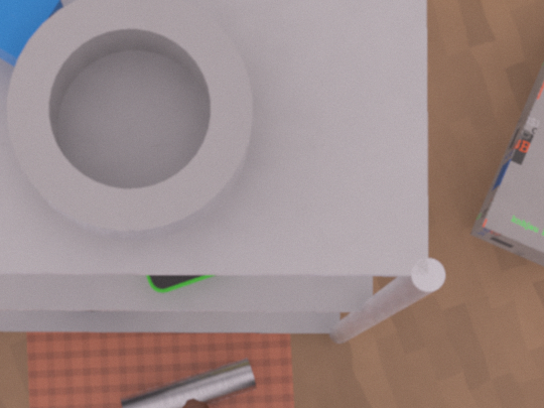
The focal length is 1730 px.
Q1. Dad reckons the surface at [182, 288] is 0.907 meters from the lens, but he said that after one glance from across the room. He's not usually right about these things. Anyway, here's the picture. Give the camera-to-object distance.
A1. 1.141 meters

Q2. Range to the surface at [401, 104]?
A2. 0.862 meters

